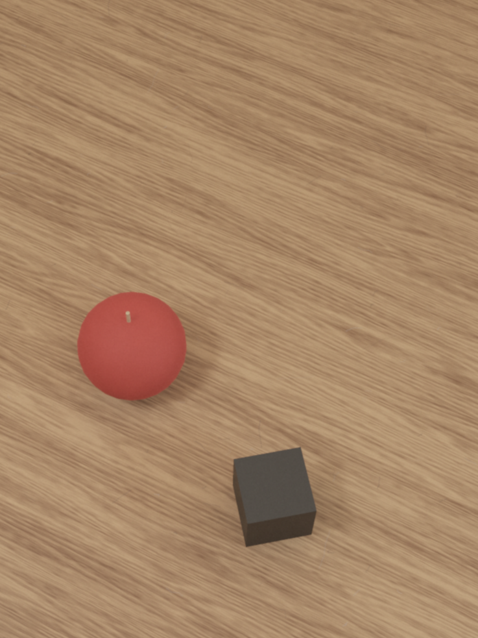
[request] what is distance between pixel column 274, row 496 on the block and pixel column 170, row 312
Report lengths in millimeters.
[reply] about 142 mm
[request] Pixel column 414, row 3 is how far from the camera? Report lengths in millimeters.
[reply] about 975 mm
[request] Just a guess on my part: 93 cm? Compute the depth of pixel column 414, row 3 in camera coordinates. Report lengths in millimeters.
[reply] about 975 mm
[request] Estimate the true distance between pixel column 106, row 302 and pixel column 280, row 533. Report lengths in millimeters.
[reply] about 188 mm
